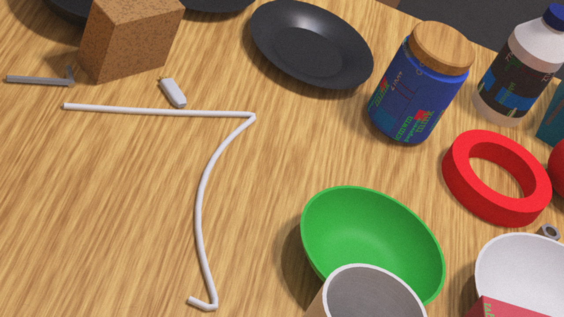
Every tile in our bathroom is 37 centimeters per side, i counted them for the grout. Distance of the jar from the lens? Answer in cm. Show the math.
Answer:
Actual size ≈ 12.4 cm
Edges: (385, 134), (454, 29)
Apparent size = √((454 − 385)² + (134 − 29)²) = 126 px
Focal length ≈ 990 px
Distance from the camera = focal length × actual size ÷ apparent size = 990 × 12.4 ÷ 126 = 97.4 cm
